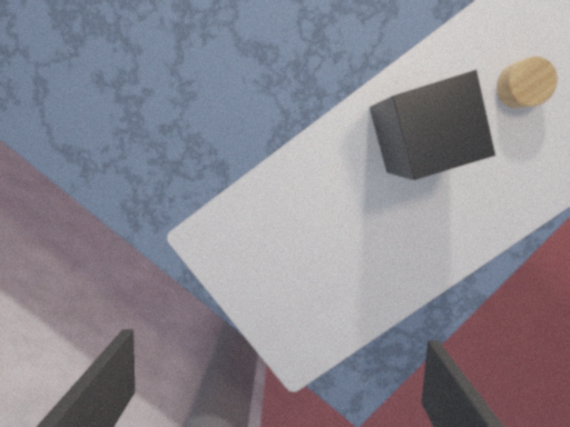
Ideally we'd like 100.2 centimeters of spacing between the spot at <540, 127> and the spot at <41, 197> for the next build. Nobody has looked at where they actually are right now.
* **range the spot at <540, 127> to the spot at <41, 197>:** 88.1 centimeters
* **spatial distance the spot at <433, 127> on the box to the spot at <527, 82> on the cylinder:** 14.2 centimeters
